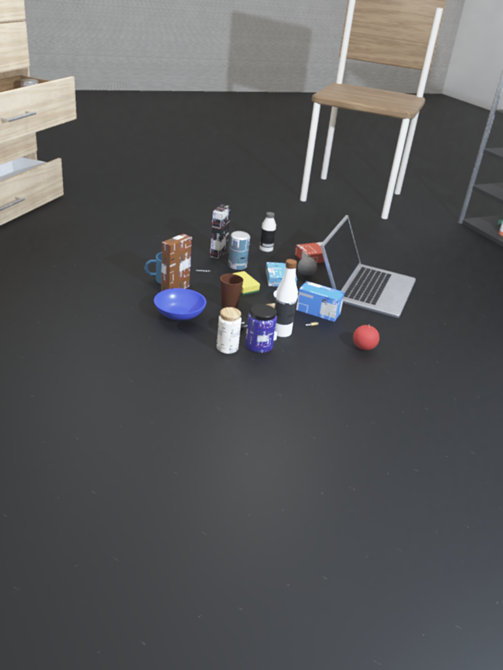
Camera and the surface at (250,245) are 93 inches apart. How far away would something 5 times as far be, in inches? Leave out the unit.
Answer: 465
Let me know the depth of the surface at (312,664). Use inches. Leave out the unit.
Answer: 39.1
